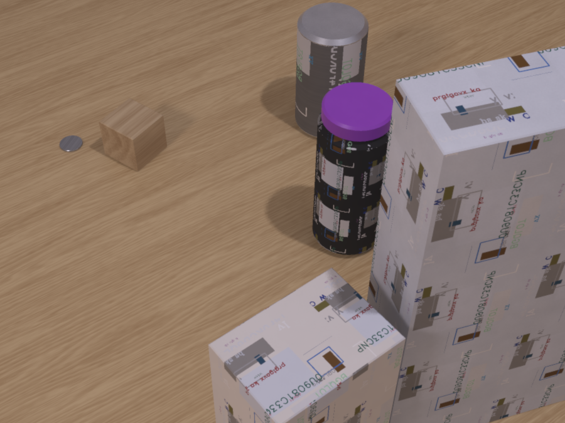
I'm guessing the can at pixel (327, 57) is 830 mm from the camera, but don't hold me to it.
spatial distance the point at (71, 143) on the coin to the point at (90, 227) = 113 mm.
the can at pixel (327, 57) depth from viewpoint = 794 mm.
